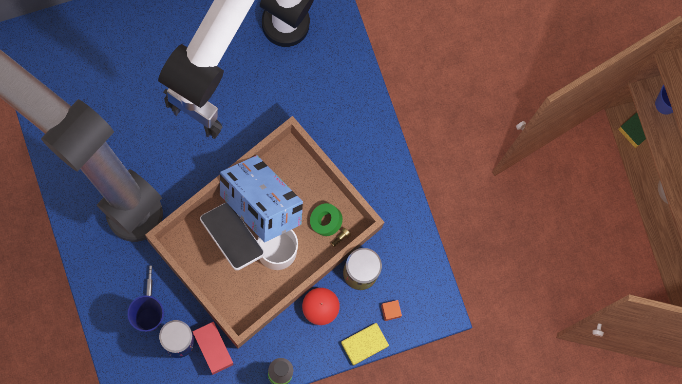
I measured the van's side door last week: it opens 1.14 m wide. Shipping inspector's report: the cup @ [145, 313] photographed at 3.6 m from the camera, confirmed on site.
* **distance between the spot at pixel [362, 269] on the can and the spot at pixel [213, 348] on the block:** 0.42 m.
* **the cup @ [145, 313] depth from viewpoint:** 3.6 m.
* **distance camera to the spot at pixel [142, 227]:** 3.61 m.
